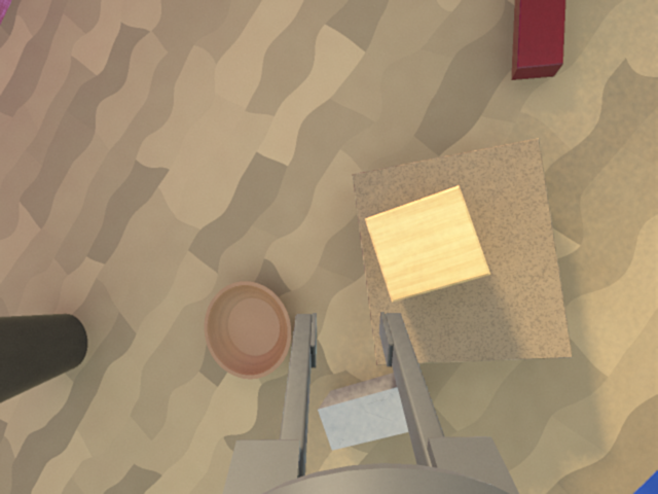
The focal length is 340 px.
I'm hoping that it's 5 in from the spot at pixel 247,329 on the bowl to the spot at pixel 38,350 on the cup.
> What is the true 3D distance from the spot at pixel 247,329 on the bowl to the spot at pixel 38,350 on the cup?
6.9 in
